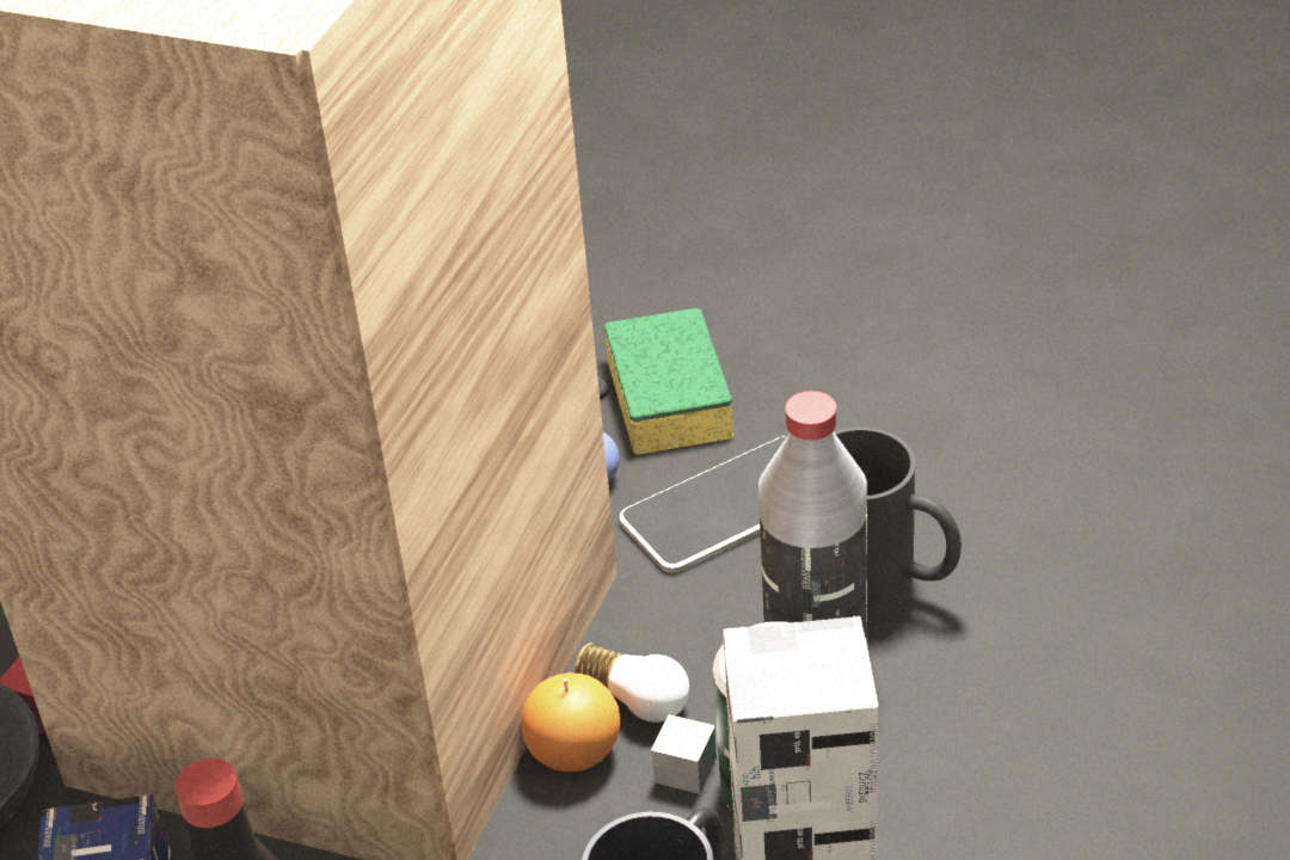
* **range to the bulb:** 1.4 metres
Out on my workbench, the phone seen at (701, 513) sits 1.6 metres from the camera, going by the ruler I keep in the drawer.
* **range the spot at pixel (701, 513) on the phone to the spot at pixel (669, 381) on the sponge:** 0.1 metres
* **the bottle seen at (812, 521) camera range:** 1.4 metres
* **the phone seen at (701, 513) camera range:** 1.6 metres
